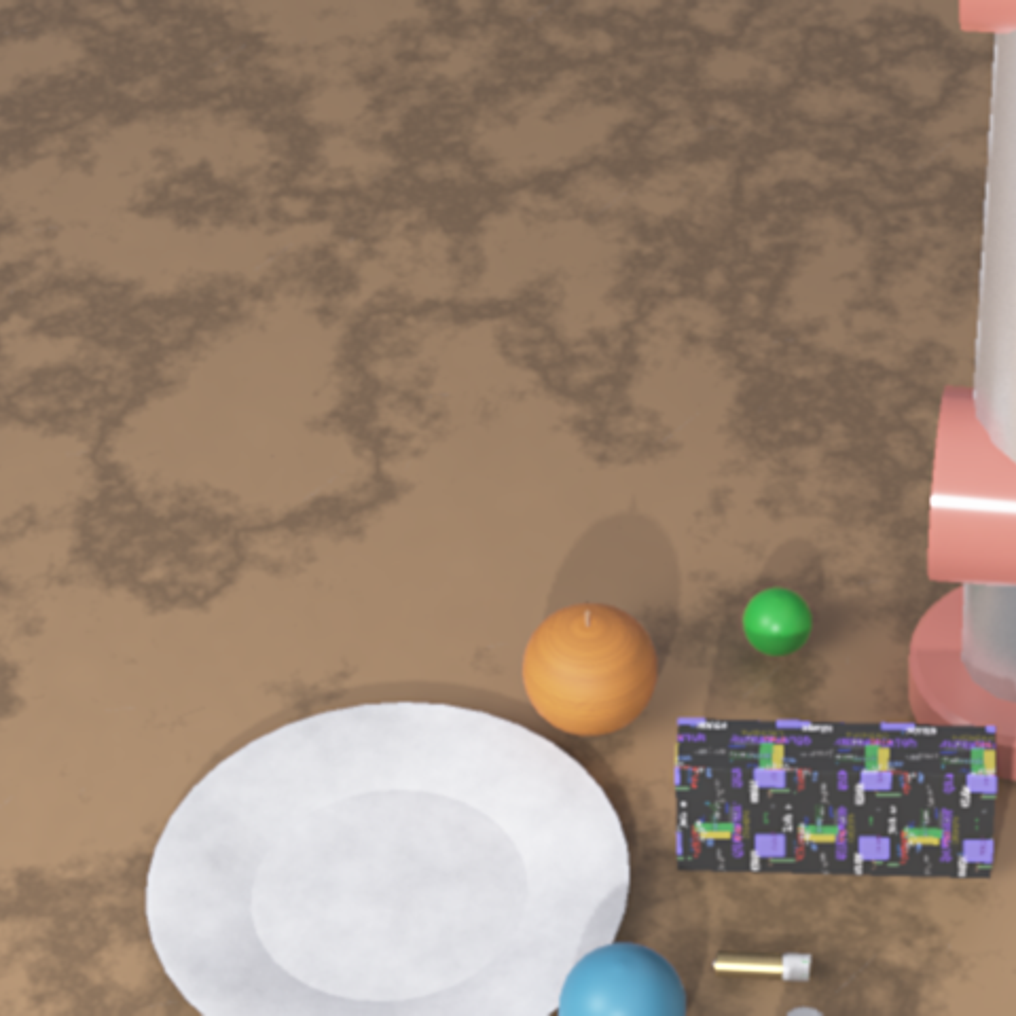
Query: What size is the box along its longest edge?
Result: 0.17m.
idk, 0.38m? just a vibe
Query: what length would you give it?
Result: 0.17m.
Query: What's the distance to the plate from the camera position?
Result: 2.12m.
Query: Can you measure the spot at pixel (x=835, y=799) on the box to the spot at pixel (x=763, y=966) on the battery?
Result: 0.1m.
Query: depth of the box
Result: 2.07m.
